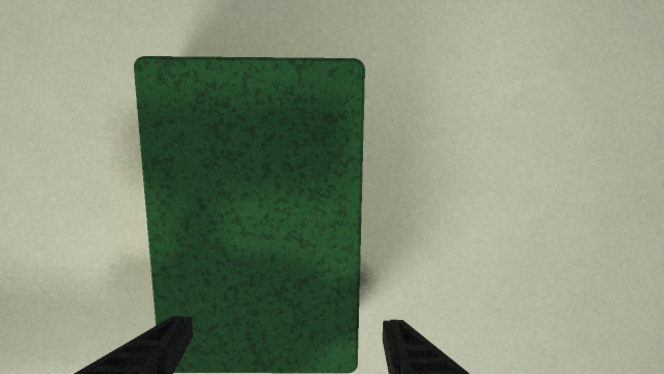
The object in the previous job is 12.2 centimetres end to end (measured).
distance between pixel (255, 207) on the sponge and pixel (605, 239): 14.8 centimetres
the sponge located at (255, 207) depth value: 14.6 centimetres
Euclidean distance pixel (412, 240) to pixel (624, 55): 10.9 centimetres
